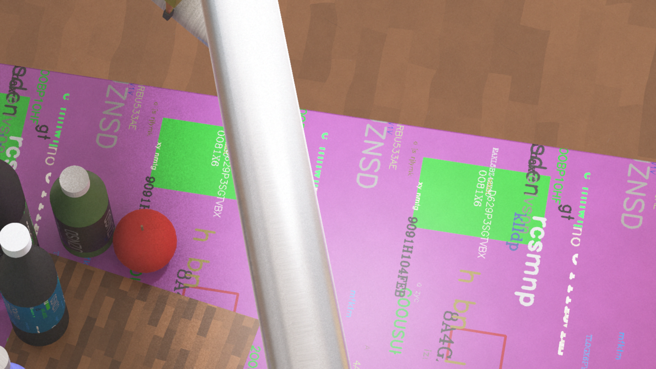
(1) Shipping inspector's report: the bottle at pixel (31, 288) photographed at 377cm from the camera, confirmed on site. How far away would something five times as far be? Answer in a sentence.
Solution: It works out to 1885cm.
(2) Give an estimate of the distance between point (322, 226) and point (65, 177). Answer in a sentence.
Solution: Taking depth into account, point (322, 226) and point (65, 177) are 57cm apart.
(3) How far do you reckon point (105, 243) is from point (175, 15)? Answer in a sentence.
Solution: A string stretched from point (105, 243) to point (175, 15) would measure 32cm.
